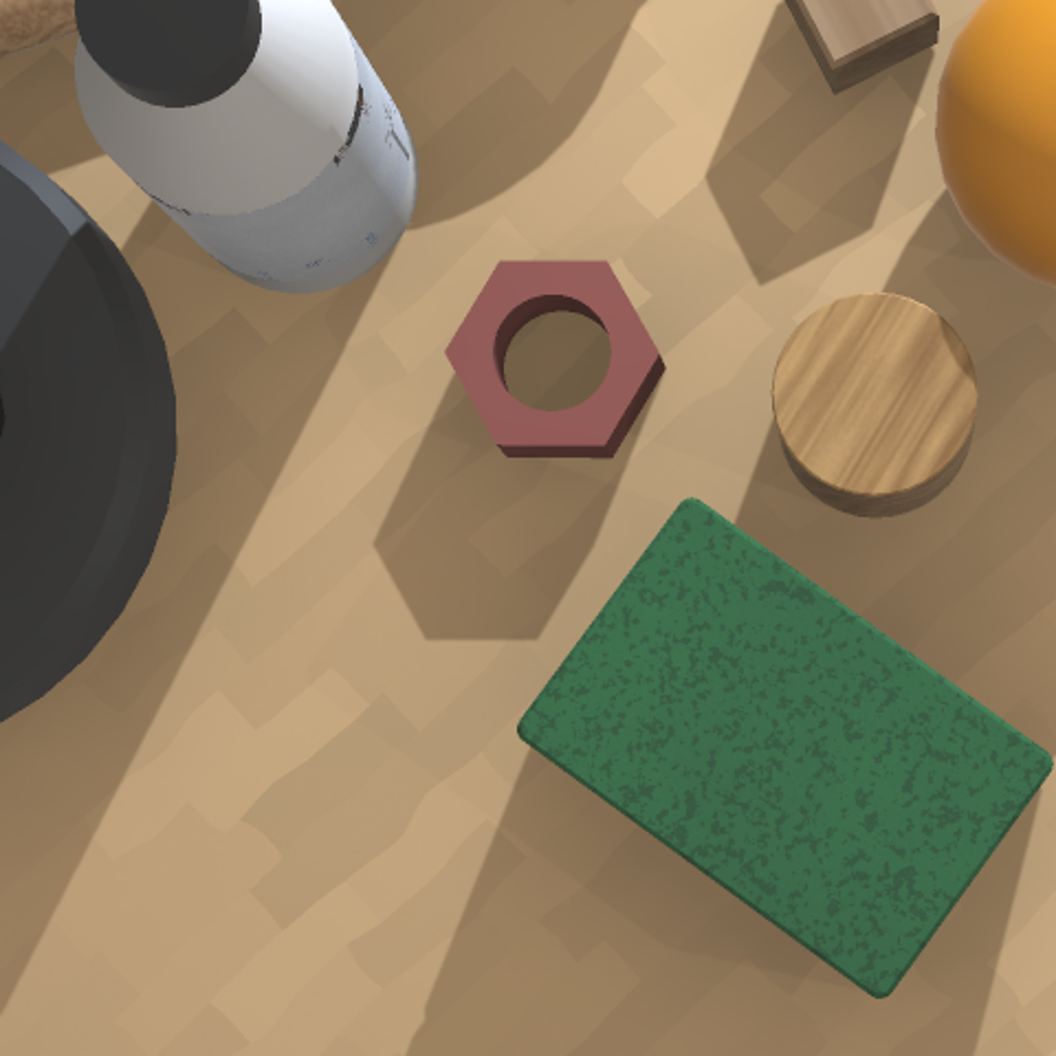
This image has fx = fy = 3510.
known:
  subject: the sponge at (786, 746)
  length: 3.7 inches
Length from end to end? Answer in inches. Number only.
3.7

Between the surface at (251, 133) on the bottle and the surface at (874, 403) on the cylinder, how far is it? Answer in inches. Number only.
5.7

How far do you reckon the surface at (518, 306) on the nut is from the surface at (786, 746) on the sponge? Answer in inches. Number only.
4.4

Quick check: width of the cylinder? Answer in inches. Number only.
1.7

